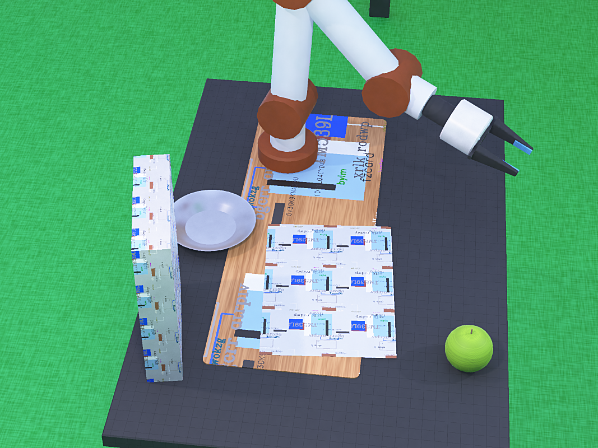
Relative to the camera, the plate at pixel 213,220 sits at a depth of 7 ft.
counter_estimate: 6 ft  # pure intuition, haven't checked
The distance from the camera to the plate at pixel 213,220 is 7 ft.
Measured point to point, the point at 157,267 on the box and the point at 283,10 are 2 ft apart.
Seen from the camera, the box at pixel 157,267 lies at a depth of 5 ft.
